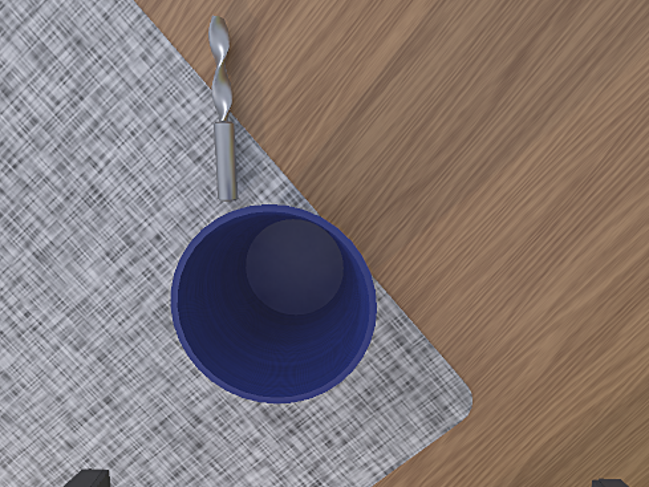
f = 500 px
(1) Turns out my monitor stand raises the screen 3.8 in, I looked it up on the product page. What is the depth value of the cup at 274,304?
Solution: 11.2 in.
